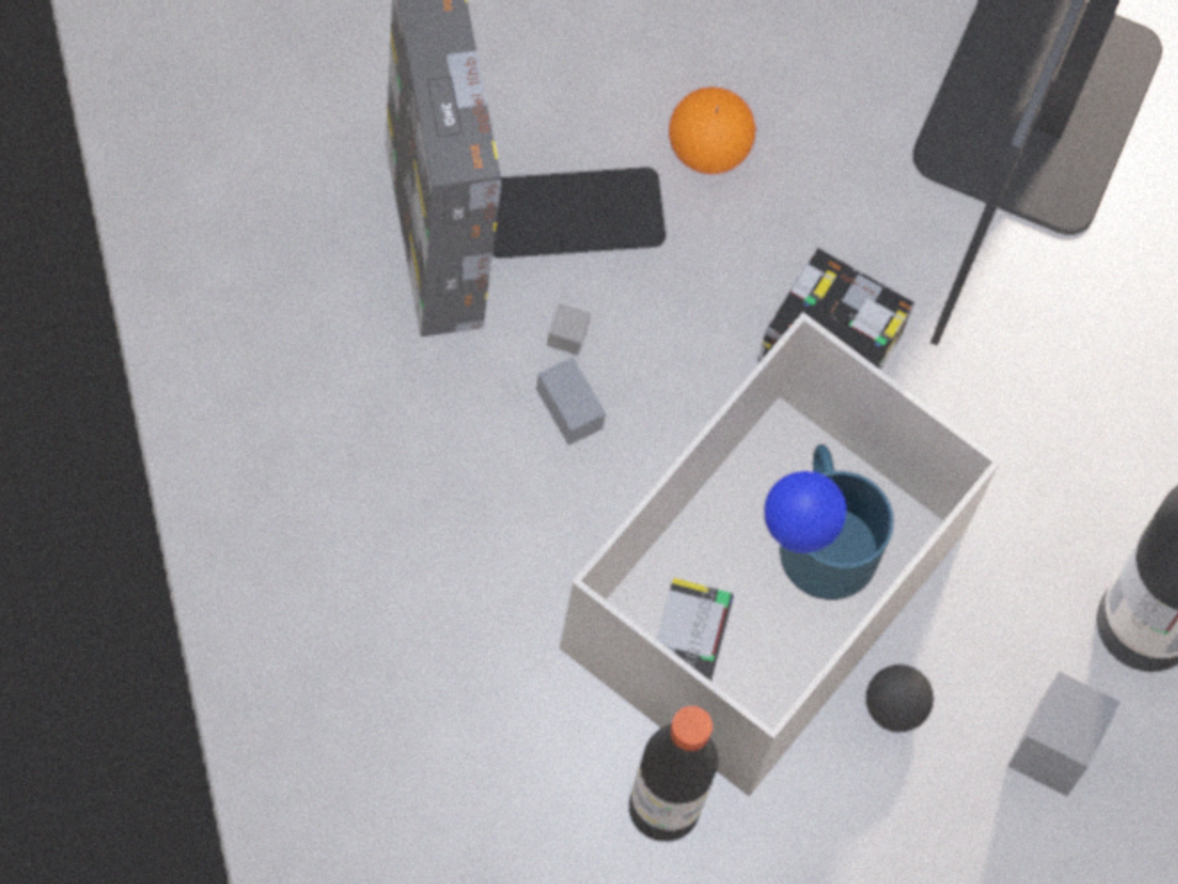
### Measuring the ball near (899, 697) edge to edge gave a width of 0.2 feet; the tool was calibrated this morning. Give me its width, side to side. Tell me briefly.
Based on your figure, 0.2 feet.

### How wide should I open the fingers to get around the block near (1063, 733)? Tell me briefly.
0.2 feet

